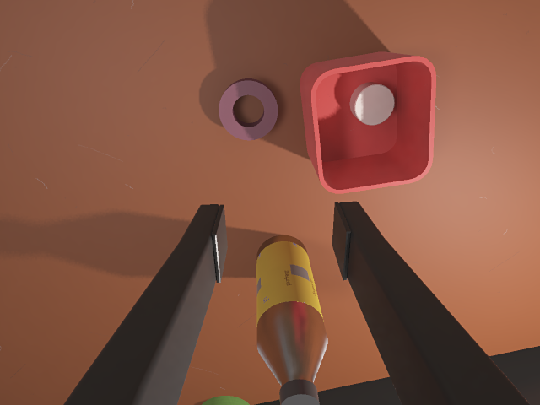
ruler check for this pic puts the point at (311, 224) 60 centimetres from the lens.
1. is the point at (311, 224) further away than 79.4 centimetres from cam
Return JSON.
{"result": false}
